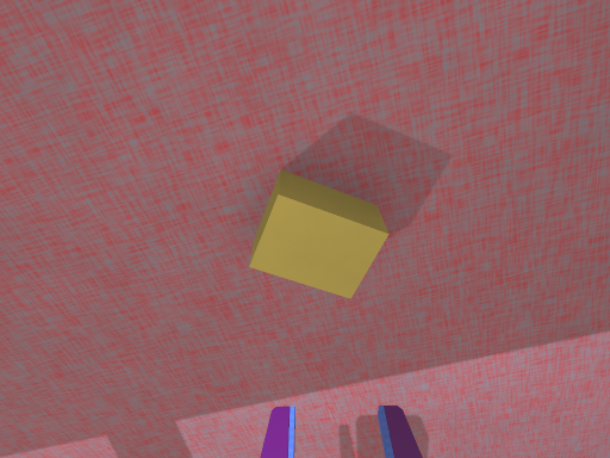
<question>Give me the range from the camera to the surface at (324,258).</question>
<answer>25.5 centimeters.</answer>
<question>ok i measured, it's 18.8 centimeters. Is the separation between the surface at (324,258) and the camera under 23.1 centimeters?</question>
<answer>Yes.</answer>
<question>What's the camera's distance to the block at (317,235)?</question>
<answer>18.1 centimeters.</answer>
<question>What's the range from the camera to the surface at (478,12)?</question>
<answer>16.4 centimeters.</answer>
